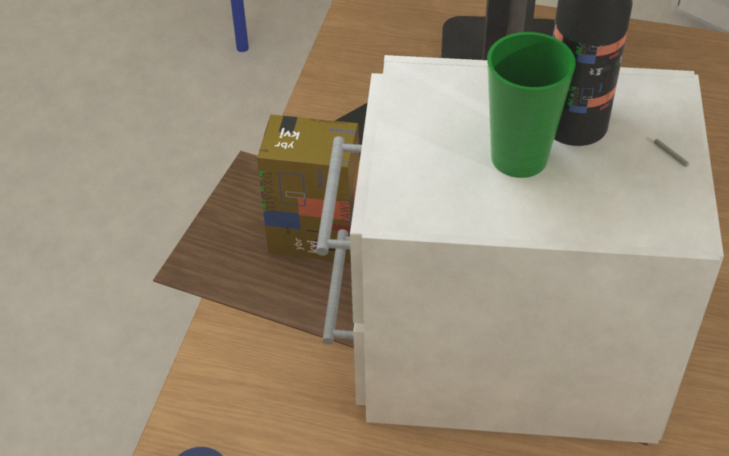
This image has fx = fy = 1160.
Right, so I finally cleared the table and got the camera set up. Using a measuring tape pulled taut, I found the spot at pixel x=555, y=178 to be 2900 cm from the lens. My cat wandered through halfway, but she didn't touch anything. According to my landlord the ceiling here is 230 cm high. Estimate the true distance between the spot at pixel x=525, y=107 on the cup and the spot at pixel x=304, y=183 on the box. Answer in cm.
I get 35.7 cm.
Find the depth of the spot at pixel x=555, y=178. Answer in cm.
Roughly 100.9 cm. The 2900 cm figure must have the wrong number or unit.
